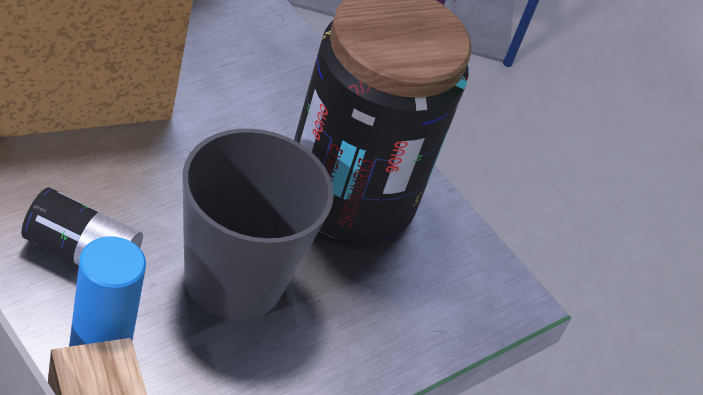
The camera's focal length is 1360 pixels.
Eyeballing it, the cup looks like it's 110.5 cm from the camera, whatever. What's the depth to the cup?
80.3 cm
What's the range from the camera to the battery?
76.8 cm
